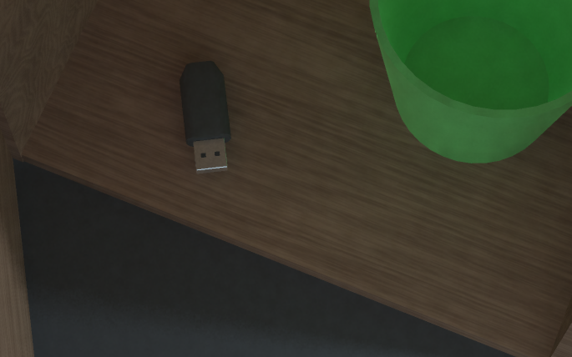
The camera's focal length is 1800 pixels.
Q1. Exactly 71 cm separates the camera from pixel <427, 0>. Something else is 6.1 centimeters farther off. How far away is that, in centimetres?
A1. That would be 77.1 centimeters.

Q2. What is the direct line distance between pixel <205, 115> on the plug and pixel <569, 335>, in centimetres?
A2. I get 17 centimeters.

